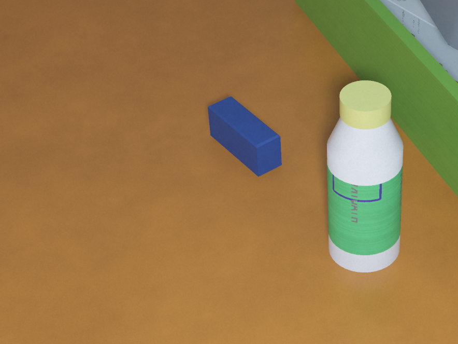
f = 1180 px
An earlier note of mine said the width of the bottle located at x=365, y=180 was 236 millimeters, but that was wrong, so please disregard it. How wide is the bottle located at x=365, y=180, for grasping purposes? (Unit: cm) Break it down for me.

Depth ≈ 70.5 cm
Edge pixels: (327, 176), (402, 176)
Size in pixels = 402 - 327 = 75 px
True size = depth · size in pixels / focal length = 70.5 · 75 / 1180 = 4.5 cm
